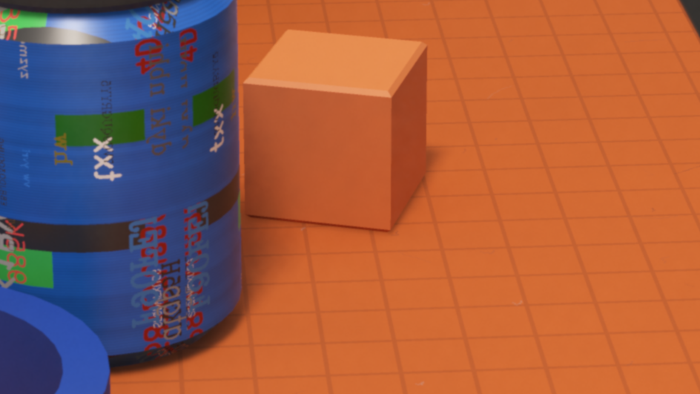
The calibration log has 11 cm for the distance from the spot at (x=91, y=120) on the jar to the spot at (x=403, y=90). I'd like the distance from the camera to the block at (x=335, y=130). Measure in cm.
68
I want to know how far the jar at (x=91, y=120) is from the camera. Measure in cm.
59
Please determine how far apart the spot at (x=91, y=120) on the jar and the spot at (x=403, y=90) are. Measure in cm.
11
